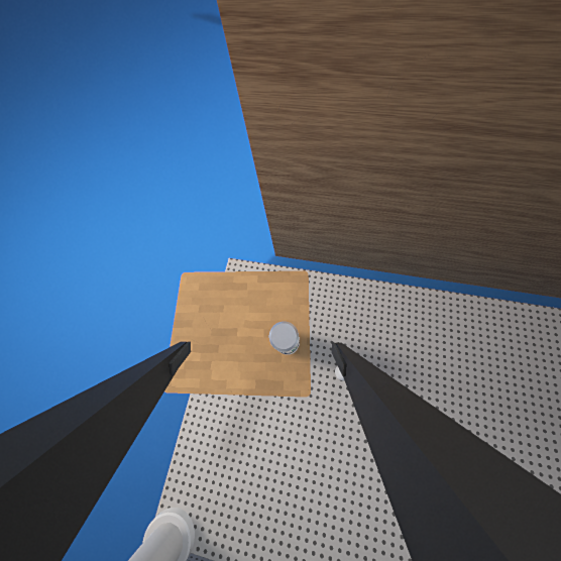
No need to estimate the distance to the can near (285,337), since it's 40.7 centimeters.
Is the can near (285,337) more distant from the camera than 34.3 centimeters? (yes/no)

yes

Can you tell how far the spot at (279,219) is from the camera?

96.6 centimeters

